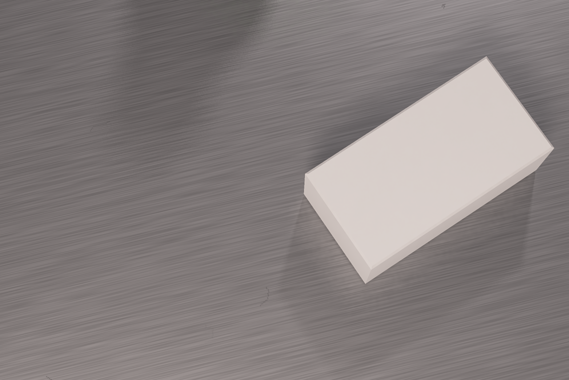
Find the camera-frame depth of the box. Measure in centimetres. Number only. 40.6
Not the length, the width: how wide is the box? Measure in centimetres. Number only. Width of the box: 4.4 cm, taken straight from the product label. 4.4
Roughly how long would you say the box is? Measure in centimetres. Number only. 7.9
